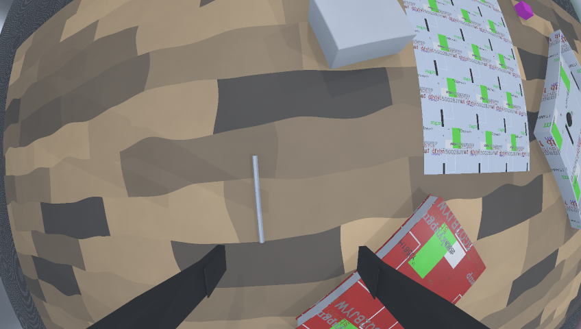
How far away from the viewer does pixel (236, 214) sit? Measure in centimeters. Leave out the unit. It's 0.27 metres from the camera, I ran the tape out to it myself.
27
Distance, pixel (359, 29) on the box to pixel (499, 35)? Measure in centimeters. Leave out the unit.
34.1
